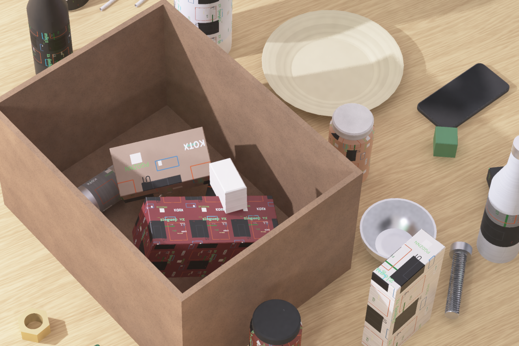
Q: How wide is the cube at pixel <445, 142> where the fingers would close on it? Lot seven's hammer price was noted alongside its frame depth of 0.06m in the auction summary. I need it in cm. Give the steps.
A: Depth ≈ 218.2 cm
Edges: (433, 141), (457, 142)
Size in the image = sqrt((457 - 433)^2 + (142 - 141)^2) = 24 px
Focal length ≈ 1500 px
True size = depth * size in the image / focal length = 218.2 * 24 / 1500 = 3.5 cm
